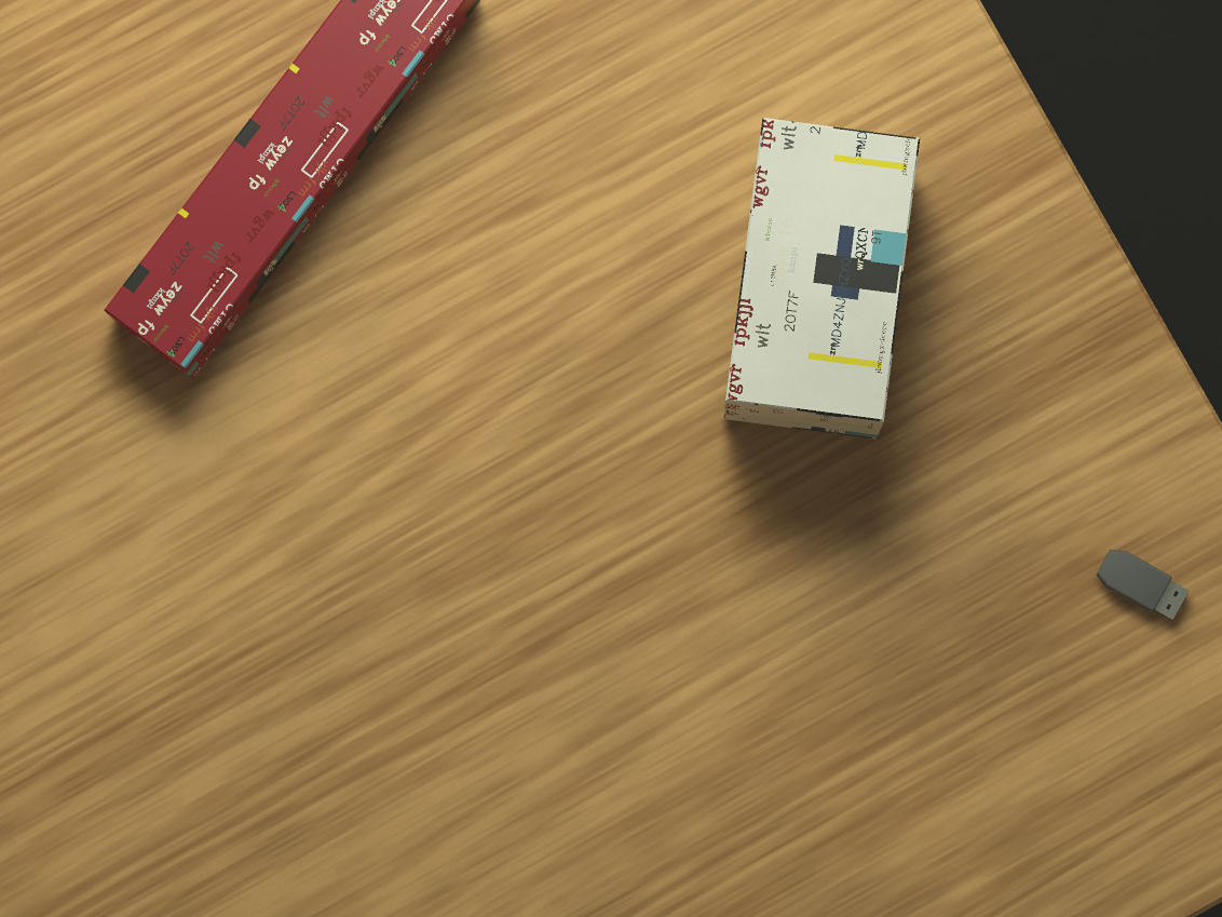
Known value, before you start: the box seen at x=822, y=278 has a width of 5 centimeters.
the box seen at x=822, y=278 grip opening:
5 centimeters.
